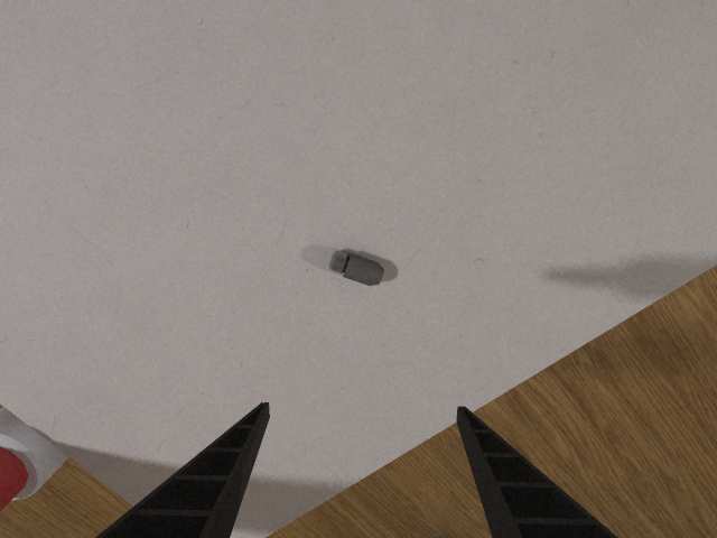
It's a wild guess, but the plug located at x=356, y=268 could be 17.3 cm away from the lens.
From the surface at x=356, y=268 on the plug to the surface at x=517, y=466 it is 21.1 cm.
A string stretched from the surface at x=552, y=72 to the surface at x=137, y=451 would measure 51.4 cm.
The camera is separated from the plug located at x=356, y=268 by 30.6 cm.
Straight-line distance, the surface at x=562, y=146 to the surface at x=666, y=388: 121.3 cm.
